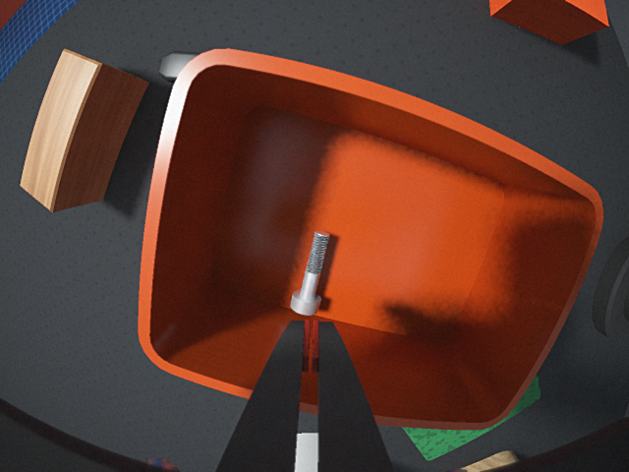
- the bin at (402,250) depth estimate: 162 mm
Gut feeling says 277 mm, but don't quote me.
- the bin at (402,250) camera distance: 162 mm
